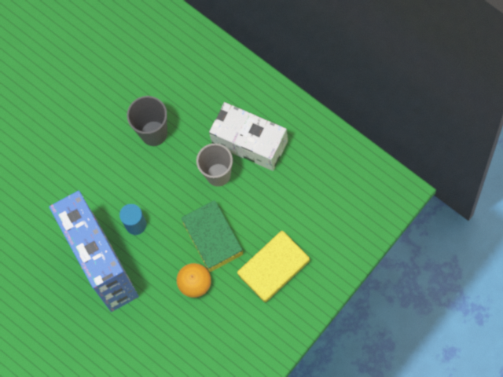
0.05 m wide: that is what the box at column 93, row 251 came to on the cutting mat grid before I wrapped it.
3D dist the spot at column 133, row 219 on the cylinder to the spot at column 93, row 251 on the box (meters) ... 0.14
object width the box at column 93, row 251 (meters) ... 0.05
